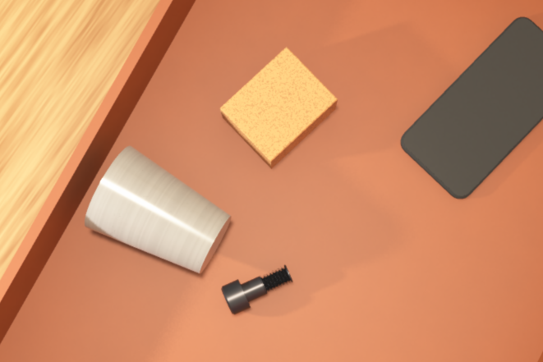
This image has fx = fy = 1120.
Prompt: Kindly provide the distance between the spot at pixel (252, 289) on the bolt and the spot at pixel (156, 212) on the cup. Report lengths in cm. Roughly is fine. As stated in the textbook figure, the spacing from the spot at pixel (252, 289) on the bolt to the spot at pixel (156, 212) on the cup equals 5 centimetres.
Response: 5

